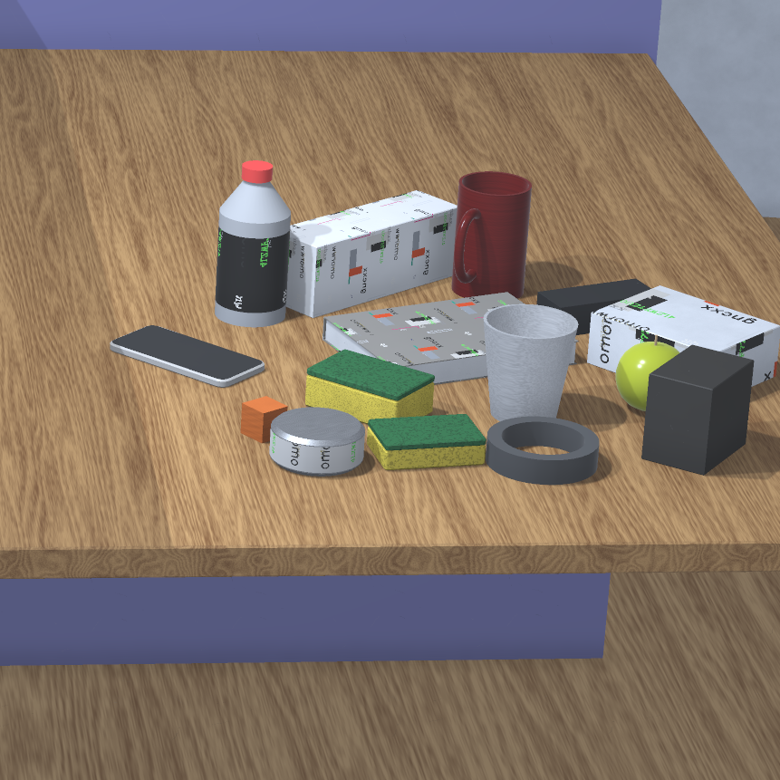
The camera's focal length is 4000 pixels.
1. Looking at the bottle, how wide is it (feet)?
0.2 feet
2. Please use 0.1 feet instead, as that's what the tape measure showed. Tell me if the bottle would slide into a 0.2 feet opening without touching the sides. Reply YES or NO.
YES
